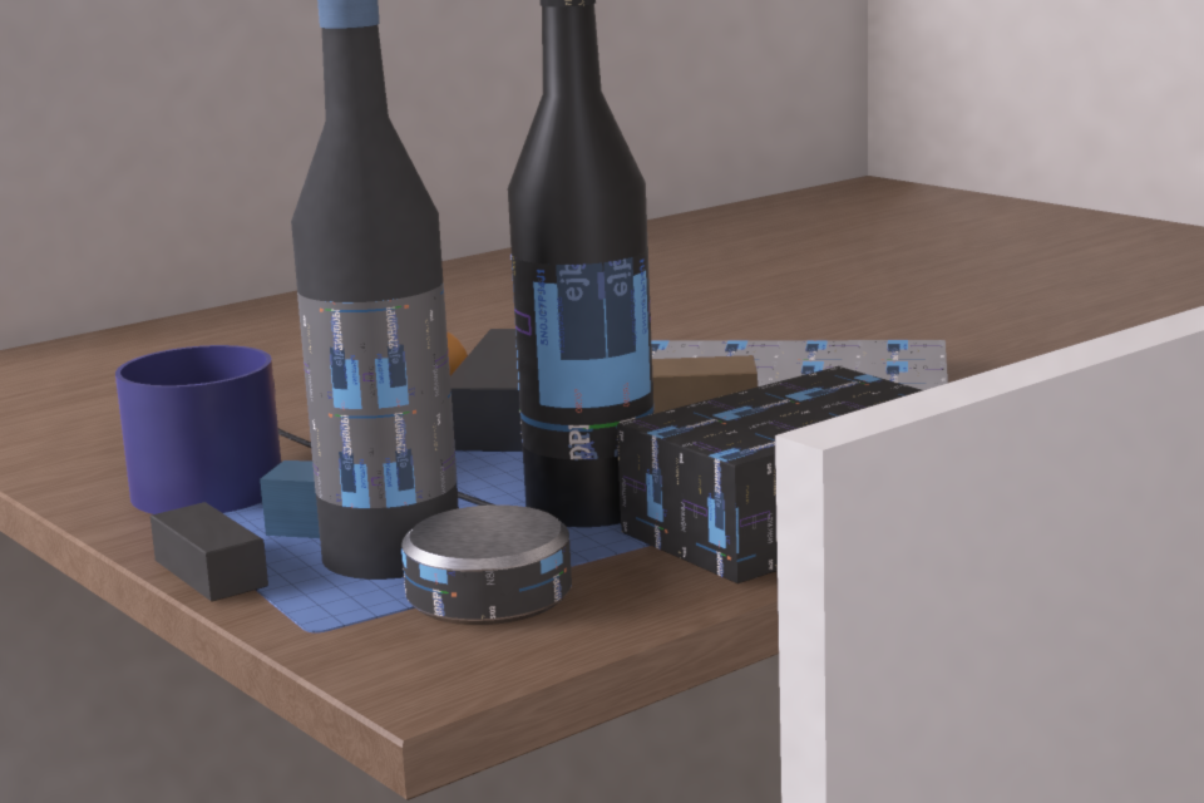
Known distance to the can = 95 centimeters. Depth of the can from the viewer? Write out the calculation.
Depth = 95.0 cm, as given
No estimate is needed, so the answer is 95.0 cm.
